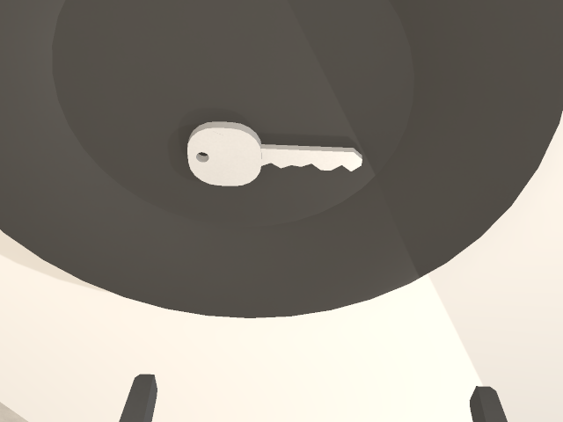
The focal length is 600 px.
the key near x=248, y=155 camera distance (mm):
189
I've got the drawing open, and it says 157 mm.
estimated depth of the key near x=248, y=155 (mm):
157
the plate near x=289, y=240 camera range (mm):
179
